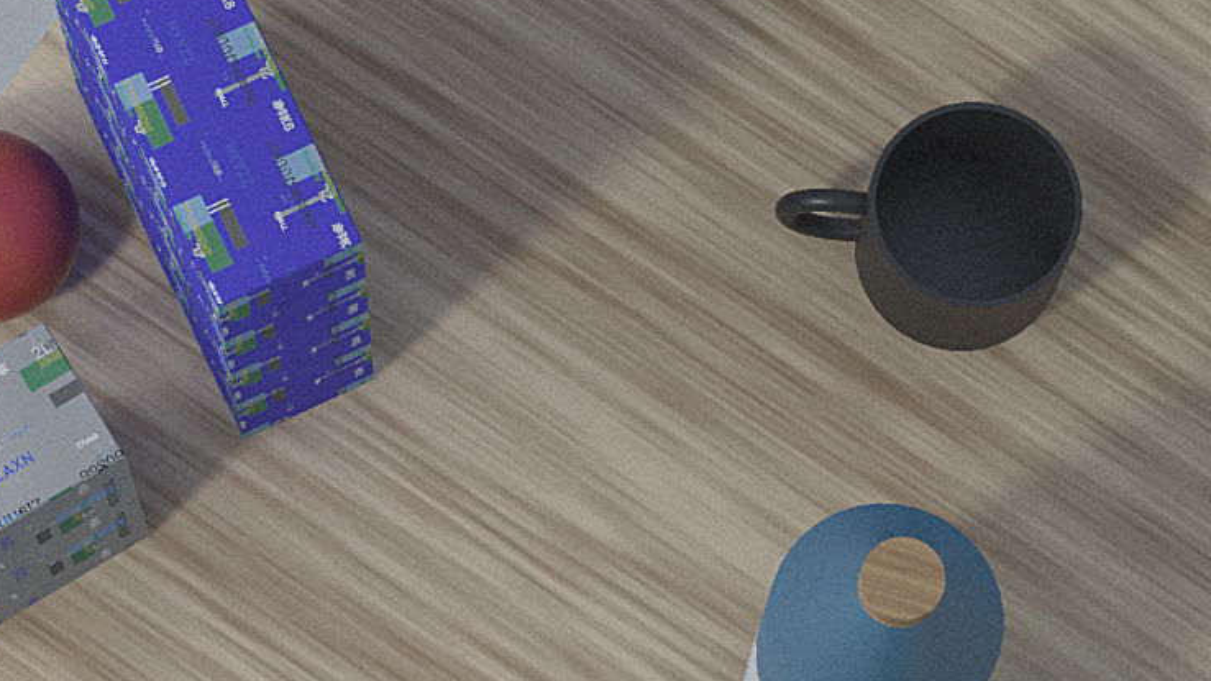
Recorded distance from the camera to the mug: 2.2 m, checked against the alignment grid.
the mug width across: 0.1 m.
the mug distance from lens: 2.2 m.
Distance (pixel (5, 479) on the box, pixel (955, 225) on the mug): 0.45 m.
